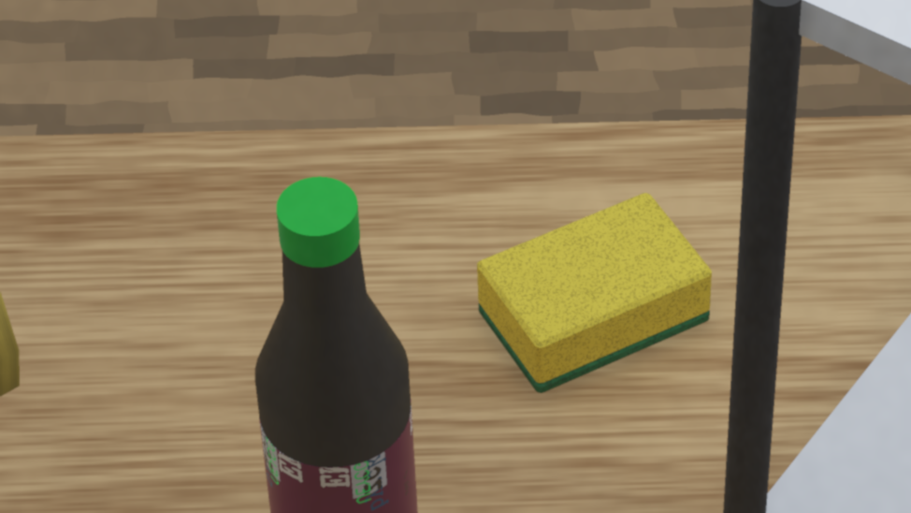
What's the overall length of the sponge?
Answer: about 97 mm
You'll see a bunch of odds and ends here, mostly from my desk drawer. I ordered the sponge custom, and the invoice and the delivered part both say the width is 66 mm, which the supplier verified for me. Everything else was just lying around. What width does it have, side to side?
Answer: 66 mm
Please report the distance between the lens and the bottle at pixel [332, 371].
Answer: about 1112 mm
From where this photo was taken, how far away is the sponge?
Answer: about 1313 mm
